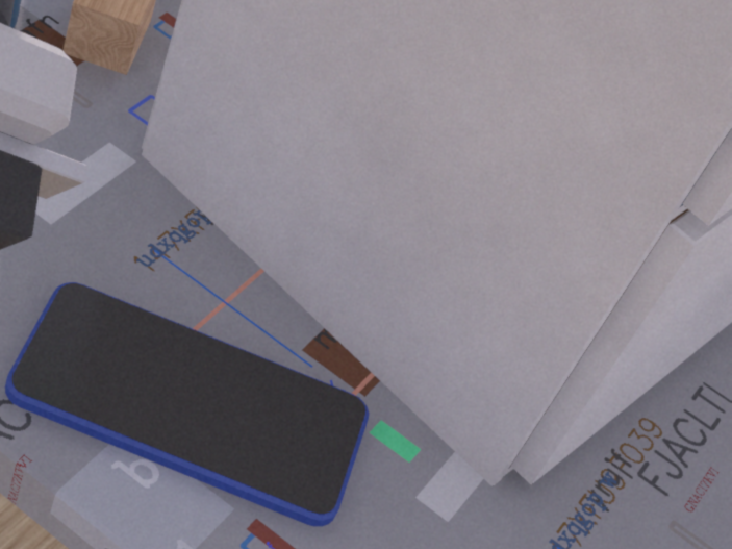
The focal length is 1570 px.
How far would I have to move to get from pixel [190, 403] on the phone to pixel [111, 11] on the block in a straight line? approx. 22.1 cm
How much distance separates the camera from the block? approx. 76.9 cm
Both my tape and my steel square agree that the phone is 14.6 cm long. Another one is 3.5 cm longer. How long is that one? 18.1 cm
